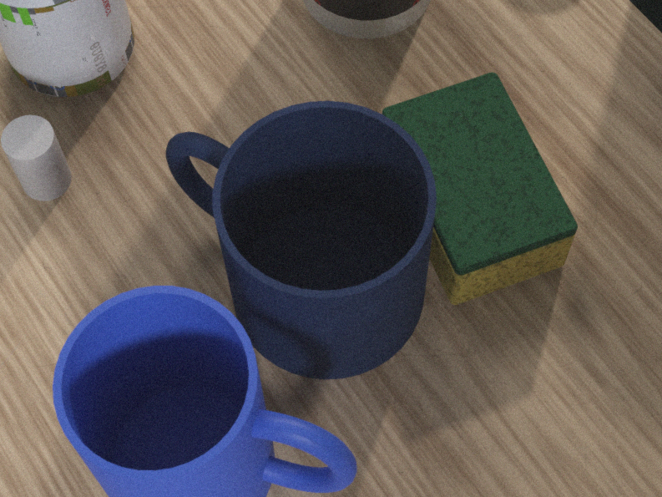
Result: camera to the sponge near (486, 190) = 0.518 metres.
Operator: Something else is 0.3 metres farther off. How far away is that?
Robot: 0.818 metres.
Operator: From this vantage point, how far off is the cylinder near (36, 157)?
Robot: Approx. 0.529 metres.
